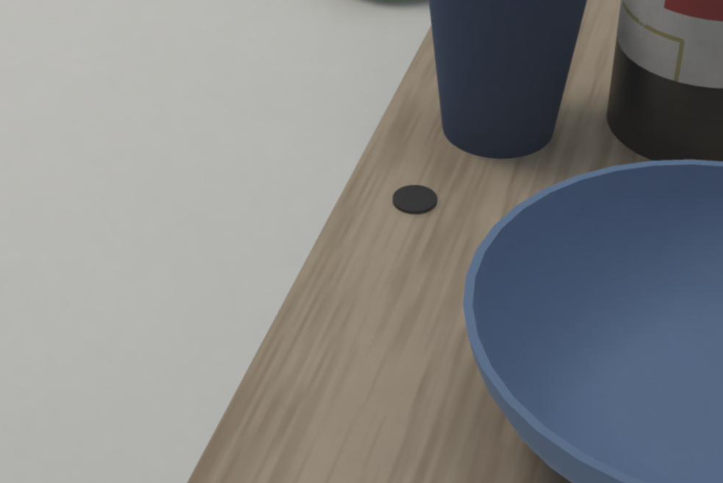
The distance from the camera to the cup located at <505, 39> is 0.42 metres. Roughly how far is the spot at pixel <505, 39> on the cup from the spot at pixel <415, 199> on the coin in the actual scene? Straight line: 0.058 metres.
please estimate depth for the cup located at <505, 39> That's 0.42 metres.
